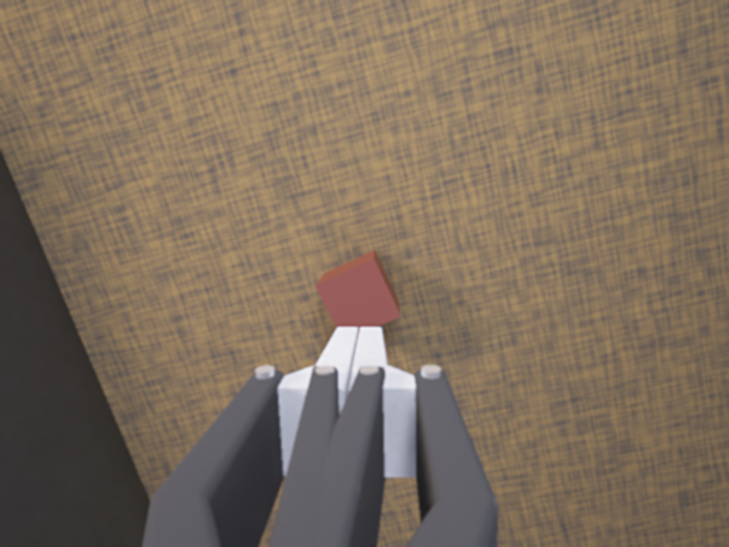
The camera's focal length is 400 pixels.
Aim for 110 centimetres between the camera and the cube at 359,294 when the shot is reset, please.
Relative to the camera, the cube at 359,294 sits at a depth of 31.5 centimetres.
